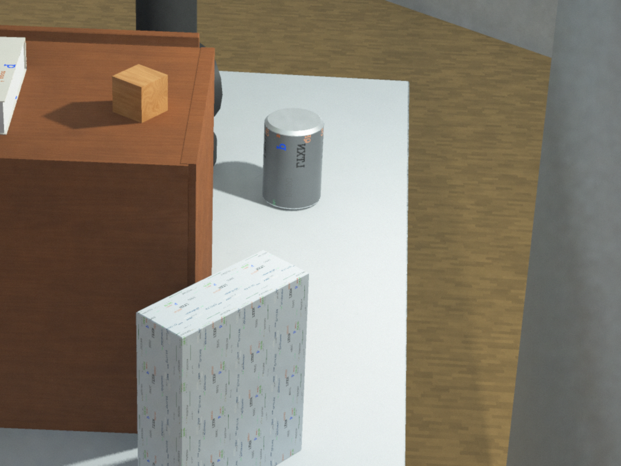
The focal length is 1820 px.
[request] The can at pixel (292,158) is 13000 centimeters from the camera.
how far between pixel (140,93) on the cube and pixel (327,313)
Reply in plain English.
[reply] Just about 42 centimeters.
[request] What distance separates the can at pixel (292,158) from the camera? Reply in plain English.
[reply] That 13000 centimeters doesn't fit this picture. I'd estimate 223 centimeters.
